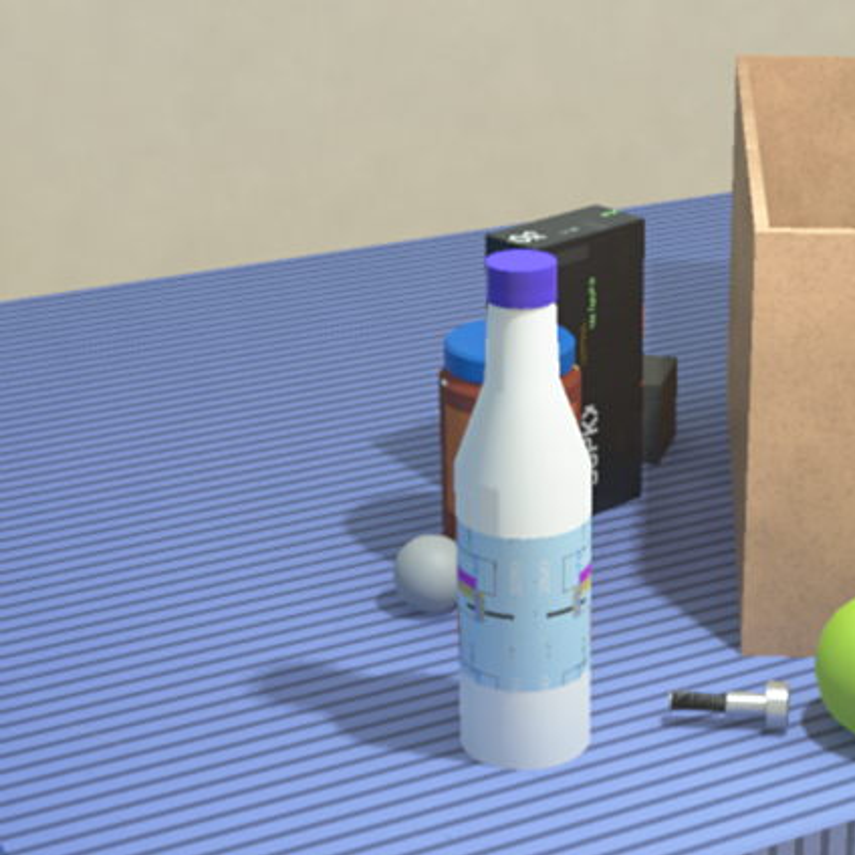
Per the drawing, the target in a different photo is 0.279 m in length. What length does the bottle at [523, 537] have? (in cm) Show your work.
Distance from the camera ≈ 97.6 cm
Edges: (522, 251), (522, 769)
Span in the image = 769 - 251 = 518 px
Focal length ≈ 2230 px
Actual span = distance from the camera * span in the image / focal length = 97.6 * 518 / 2230 = 22.7 cm
